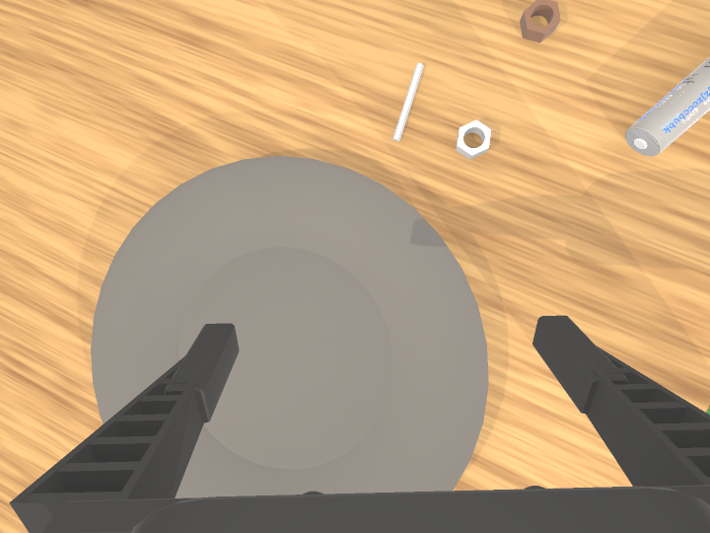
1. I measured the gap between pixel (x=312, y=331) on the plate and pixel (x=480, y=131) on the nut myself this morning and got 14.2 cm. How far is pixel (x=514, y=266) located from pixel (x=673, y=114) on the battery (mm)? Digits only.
96
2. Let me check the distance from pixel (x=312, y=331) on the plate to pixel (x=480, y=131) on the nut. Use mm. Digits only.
142
